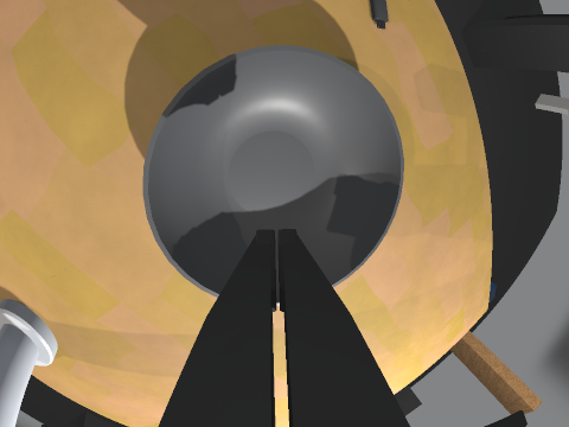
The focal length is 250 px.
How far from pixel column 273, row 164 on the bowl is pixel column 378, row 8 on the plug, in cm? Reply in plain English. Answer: The direct distance between pixel column 378, row 8 on the plug and pixel column 273, row 164 on the bowl works out to 15.4 centimeters.
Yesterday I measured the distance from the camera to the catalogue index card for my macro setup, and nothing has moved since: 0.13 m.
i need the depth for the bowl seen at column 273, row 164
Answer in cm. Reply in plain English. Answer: The camera is separated from the bowl seen at column 273, row 164 by 17.3 centimeters.
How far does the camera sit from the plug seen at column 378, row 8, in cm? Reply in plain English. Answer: Measured from the camera, the plug seen at column 378, row 8 is 14.2 centimeters away.
